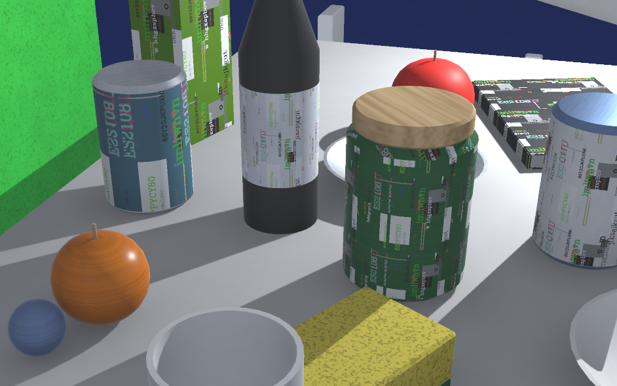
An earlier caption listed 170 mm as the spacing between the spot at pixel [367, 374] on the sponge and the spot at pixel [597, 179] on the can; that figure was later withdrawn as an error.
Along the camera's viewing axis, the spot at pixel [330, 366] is 439 mm out.
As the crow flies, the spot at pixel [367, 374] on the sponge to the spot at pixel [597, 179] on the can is 237 mm.
